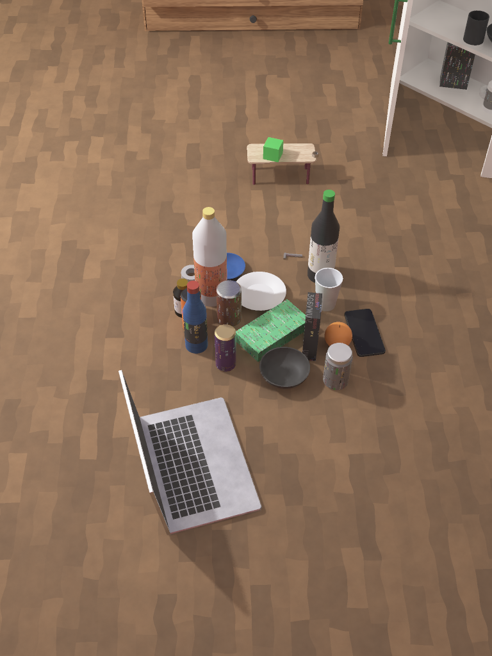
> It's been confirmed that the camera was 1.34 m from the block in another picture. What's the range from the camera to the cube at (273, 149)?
2.53 m
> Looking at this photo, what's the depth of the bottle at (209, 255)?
2.15 m
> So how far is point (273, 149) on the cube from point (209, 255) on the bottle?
0.55 m
